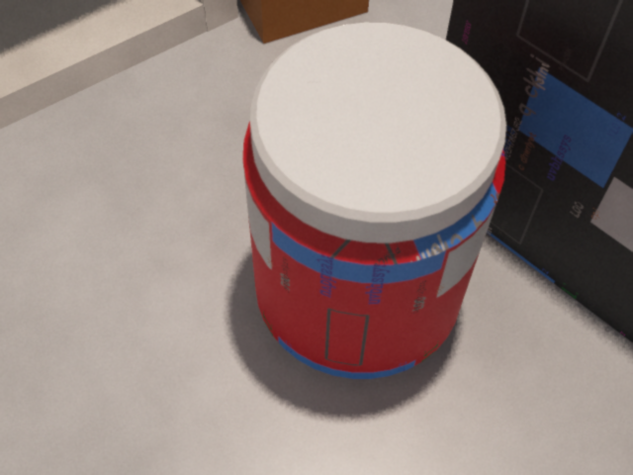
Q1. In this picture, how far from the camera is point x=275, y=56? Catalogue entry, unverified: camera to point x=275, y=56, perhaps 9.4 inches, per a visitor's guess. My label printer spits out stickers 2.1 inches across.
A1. about 16.5 inches

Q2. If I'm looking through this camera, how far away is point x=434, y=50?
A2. about 10.6 inches

